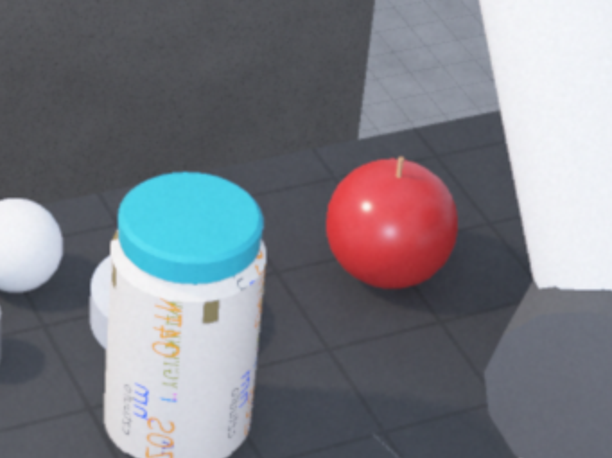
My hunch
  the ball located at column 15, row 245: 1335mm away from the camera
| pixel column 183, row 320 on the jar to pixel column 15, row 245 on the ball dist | 144mm |
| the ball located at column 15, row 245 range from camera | 1040mm |
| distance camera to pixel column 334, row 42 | 1568mm |
